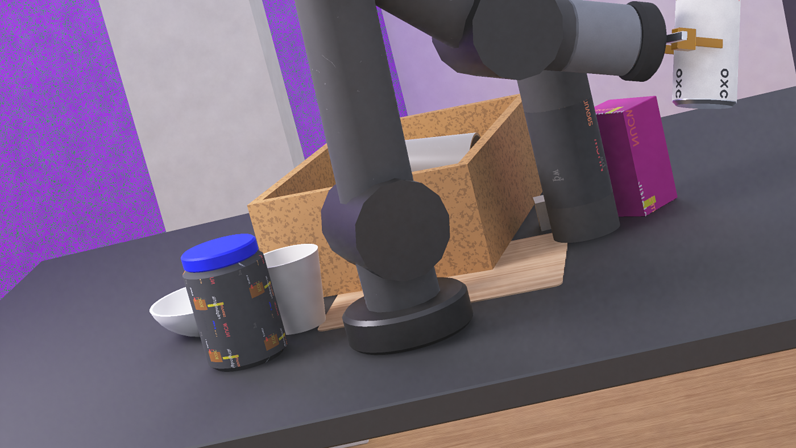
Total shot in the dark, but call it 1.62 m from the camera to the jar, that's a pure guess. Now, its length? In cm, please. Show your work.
Depth ≈ 150.9 cm
Edges: (215, 239), (252, 366)
Span in pixels = √((252 − 215)² + (366 − 239)²) = 132 px
Focal length ≈ 1500 px
Real span = depth × span in pixels / focal length = 150.9 × 132 / 1500 = 13.3 cm
